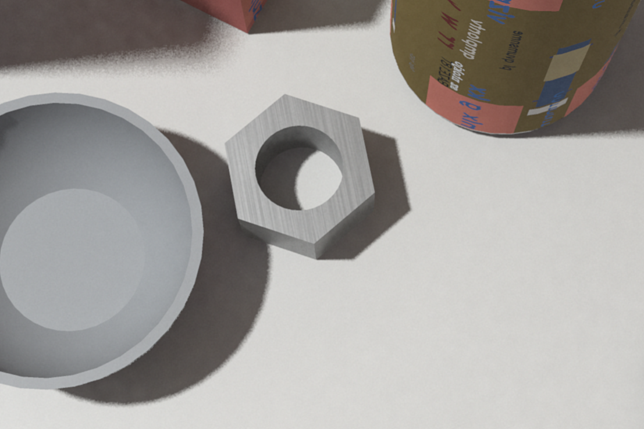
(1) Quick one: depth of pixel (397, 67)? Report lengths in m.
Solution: 0.395
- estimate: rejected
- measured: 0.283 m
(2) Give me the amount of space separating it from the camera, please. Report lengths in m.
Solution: 0.283
